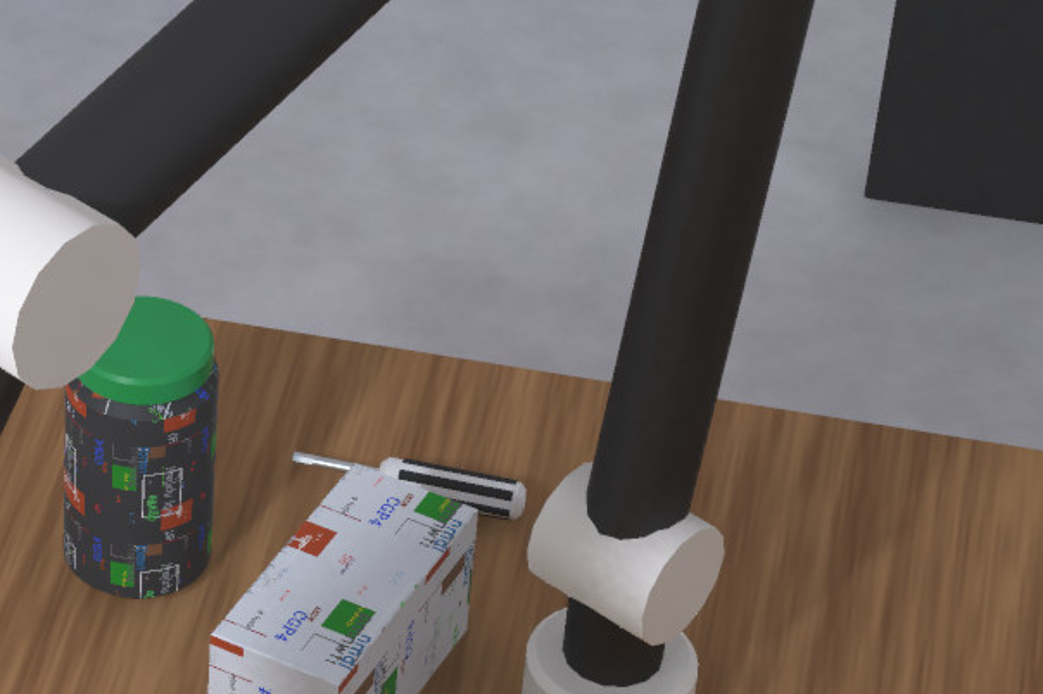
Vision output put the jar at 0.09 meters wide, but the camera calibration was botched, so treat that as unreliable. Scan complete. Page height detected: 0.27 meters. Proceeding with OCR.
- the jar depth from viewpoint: 1.84 meters
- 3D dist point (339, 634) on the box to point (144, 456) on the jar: 0.13 meters
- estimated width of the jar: 0.07 meters
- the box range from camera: 1.77 meters
